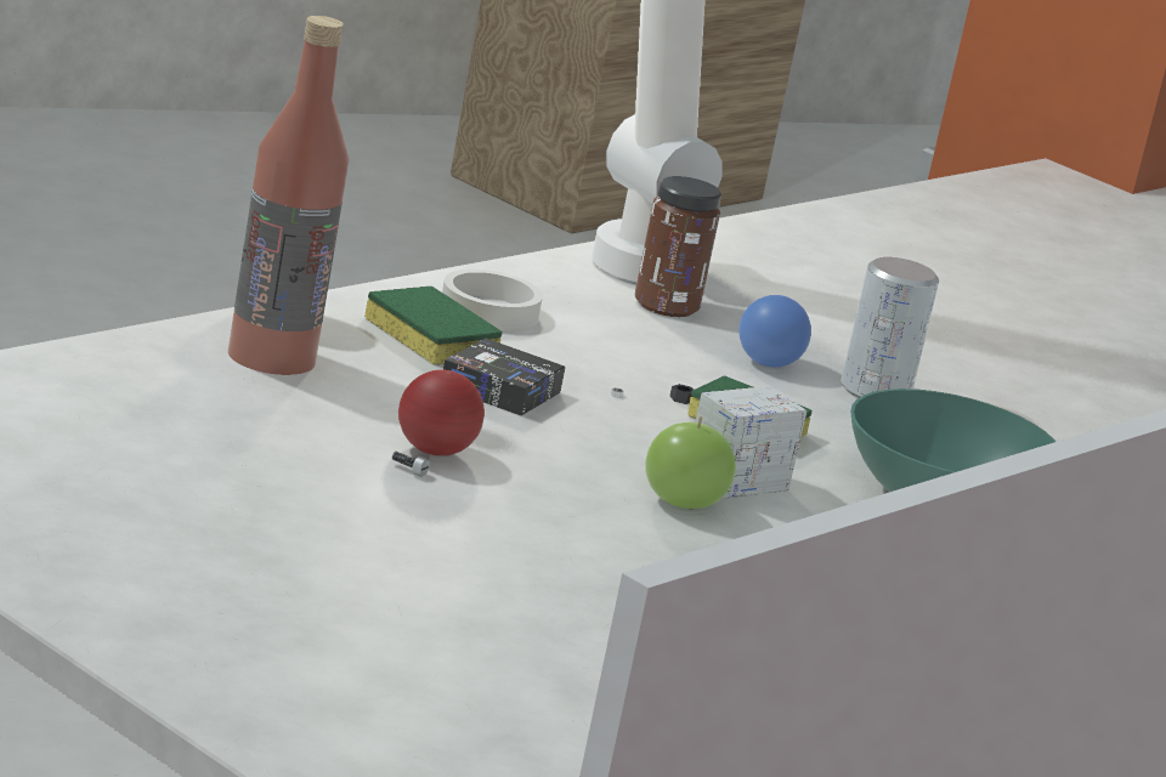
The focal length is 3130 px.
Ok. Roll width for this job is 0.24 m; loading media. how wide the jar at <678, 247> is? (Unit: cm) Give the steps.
Distance from the camera ≈ 294.0 cm
Endpoints: (645, 239), (710, 253)
Span in pixels = √((710 - 645)² + (253 - 239)²) = 66 px
Physical span = distance from the camera · span in pixels / focal length = 294.0 · 66 / 3130 = 6.2 cm
